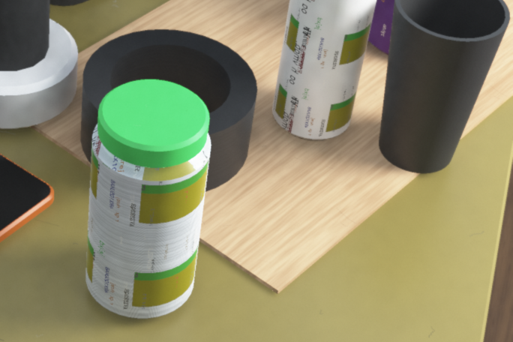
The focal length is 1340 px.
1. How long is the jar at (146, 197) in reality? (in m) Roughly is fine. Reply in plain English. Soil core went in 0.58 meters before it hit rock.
The span of the jar at (146, 197) along its longest direction is 0.14 meters.
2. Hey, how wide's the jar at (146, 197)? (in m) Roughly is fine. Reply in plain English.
The span of the jar at (146, 197) from edge to edge is 0.06 meters.
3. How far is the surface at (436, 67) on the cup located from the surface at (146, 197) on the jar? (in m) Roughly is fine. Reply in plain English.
Going straight from the surface at (436, 67) on the cup to the surface at (146, 197) on the jar covers 0.22 meters.
